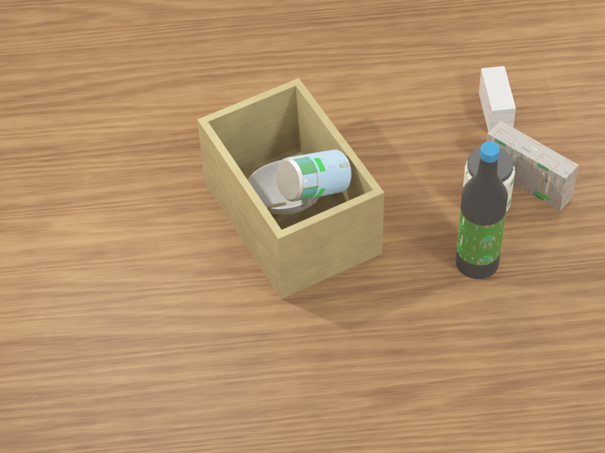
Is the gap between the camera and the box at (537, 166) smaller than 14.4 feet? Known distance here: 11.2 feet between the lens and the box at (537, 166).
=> yes
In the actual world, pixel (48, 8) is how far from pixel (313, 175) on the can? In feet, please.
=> around 3.3 feet
